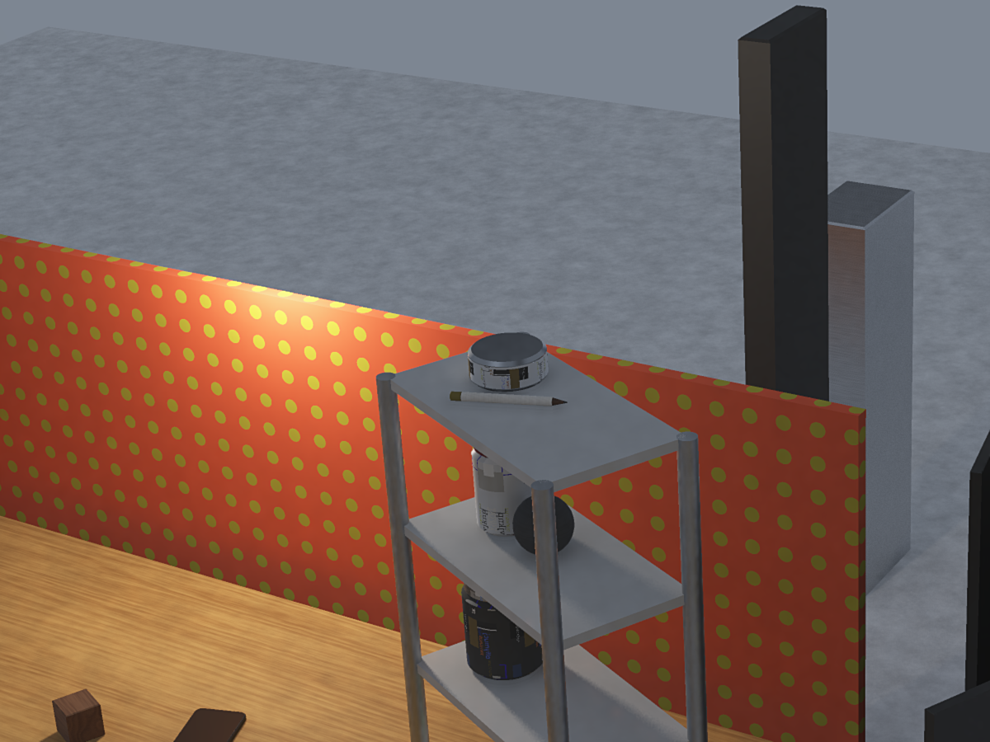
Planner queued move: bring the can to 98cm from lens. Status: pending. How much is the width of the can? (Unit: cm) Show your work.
Distance from the camera ~ 241.5 cm
Edges: (468, 361), (547, 361)
Size in the image = 547 - 468 = 79 px
Focal length ~ 2280 px
Actual size = distance from the camera * size in the image / focal length = 241.5 * 79 / 2280 = 8.4 cm
